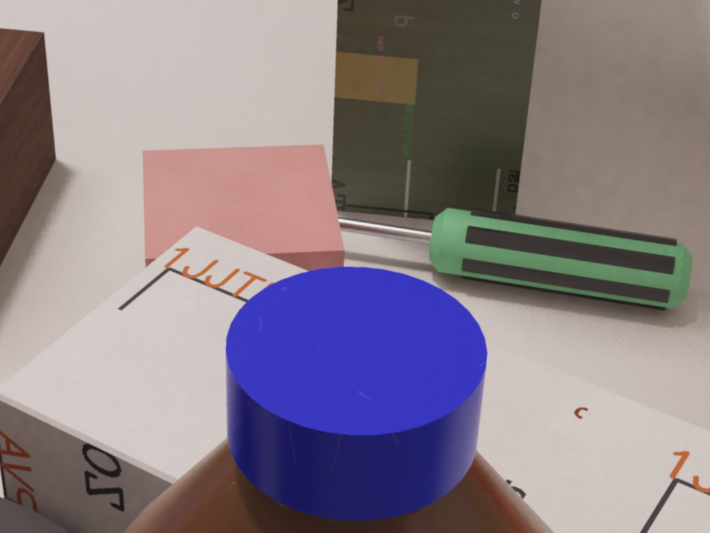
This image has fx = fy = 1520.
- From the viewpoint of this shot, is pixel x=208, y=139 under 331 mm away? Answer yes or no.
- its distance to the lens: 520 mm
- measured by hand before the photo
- no
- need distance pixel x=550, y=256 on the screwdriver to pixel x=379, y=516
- 273 mm
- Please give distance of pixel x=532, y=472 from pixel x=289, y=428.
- 126 mm
